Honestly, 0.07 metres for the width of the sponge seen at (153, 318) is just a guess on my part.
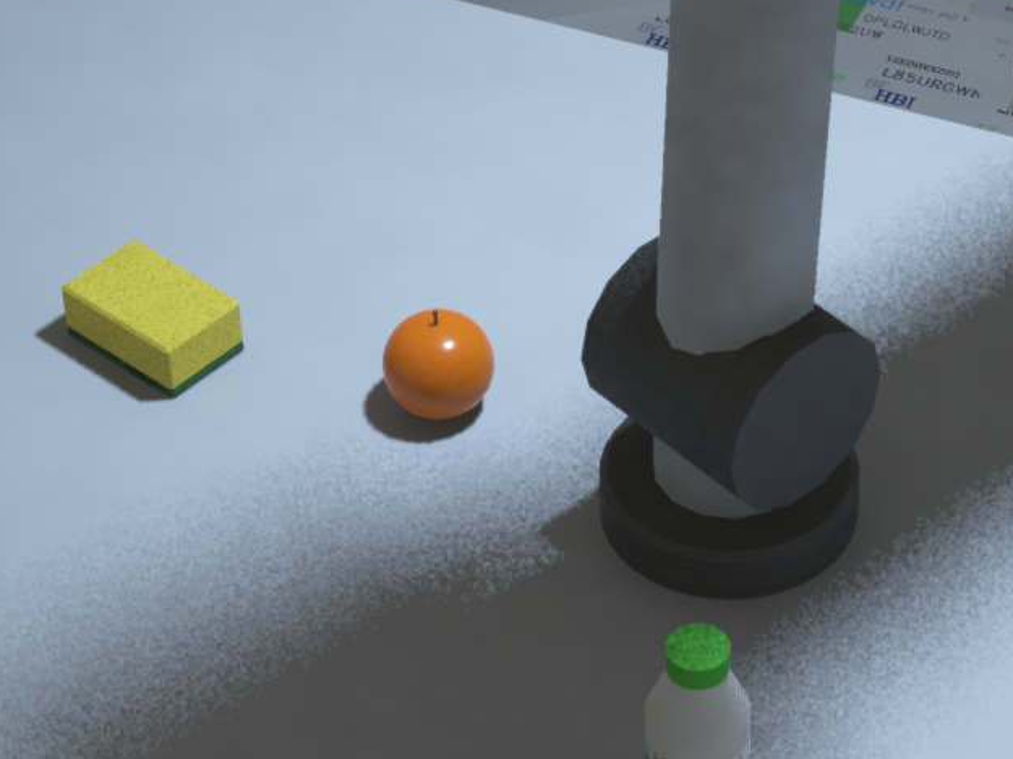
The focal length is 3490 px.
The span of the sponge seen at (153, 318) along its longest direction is 0.1 metres.
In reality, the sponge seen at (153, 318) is 0.06 metres wide.
